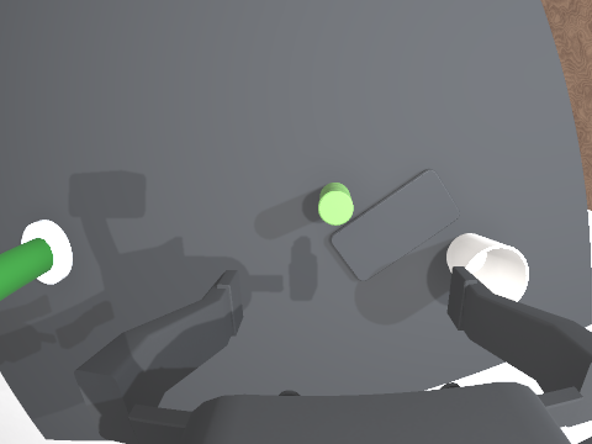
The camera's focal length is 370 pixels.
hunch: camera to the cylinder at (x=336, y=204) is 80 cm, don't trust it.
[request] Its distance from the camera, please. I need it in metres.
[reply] Seen from the camera, the cylinder at (x=336, y=204) lies at a depth of 0.346 meters.
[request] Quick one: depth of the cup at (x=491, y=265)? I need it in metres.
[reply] The z-distance from the camera to the cup at (x=491, y=265) is 0.389 meters.
